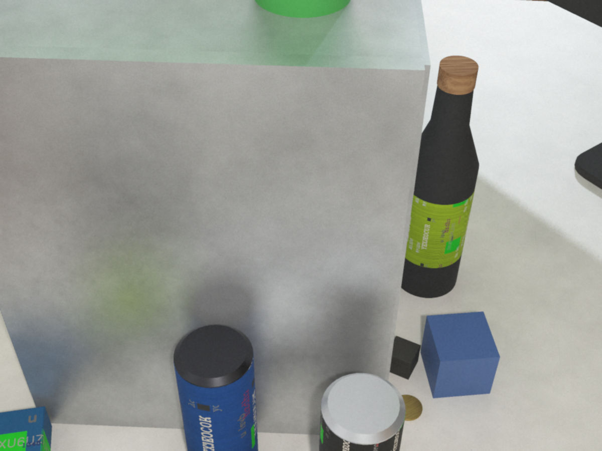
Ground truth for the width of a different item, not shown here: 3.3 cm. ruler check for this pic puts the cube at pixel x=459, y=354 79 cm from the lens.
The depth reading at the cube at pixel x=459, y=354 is 79 cm.
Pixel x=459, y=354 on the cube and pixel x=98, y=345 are 35 cm apart.
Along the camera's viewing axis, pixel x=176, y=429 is 79 cm out.
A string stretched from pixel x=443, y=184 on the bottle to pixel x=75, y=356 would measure 39 cm.
